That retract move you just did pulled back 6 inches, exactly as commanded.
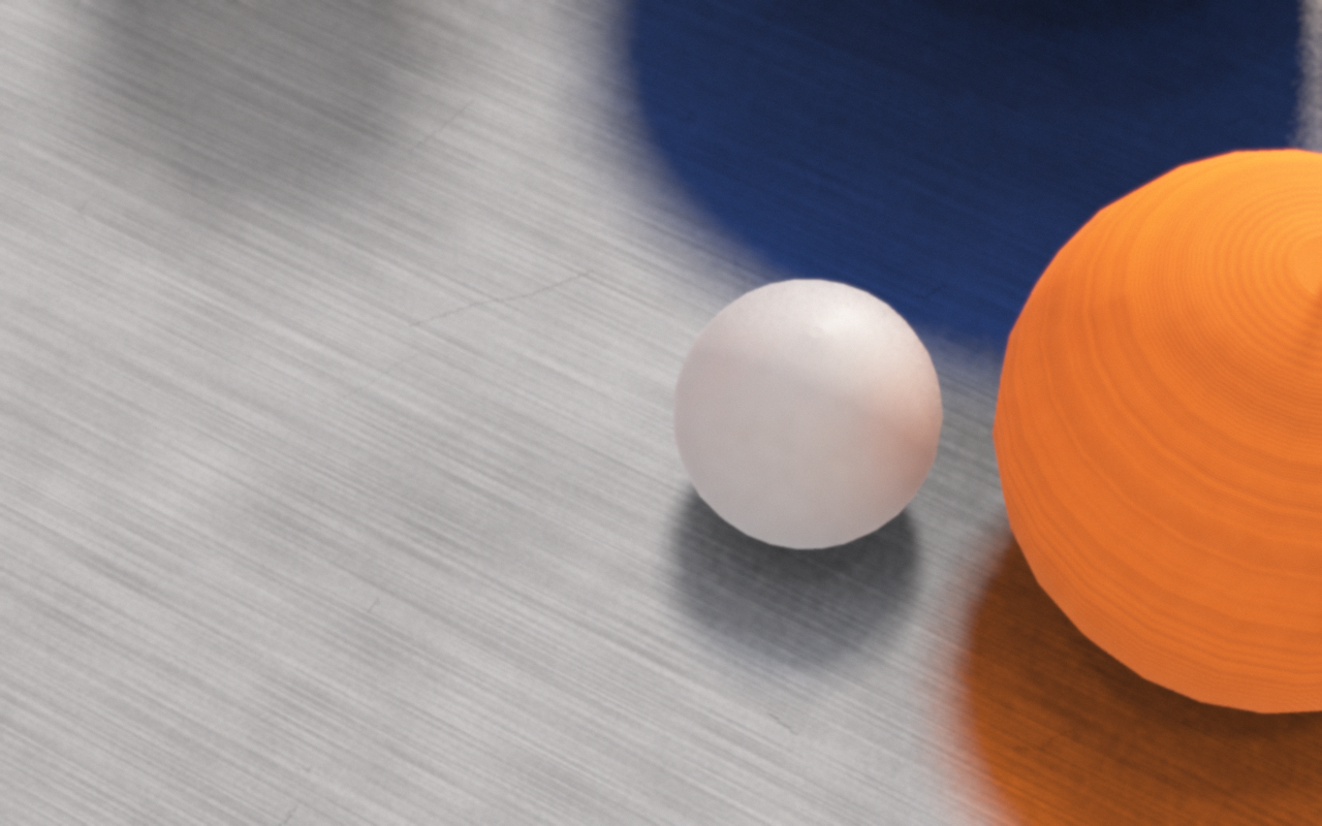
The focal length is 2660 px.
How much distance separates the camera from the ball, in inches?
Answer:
15
